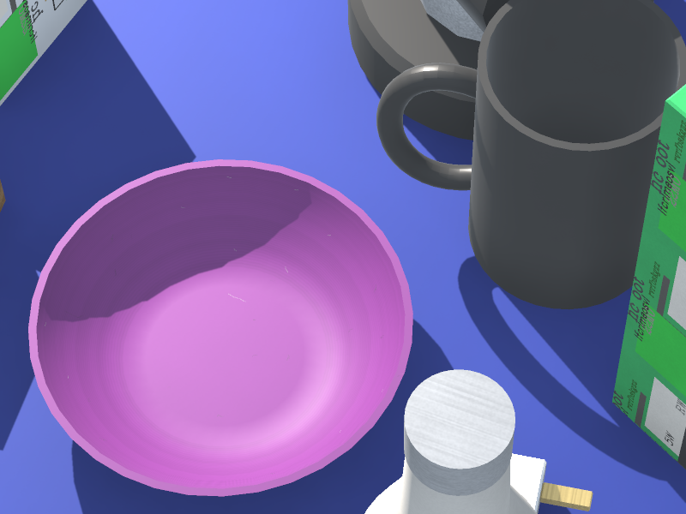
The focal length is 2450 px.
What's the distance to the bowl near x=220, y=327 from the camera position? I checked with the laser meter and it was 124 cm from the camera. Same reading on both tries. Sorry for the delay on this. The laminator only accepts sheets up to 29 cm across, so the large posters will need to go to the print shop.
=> 124 cm.
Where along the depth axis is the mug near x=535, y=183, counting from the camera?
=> Approx. 115 cm.
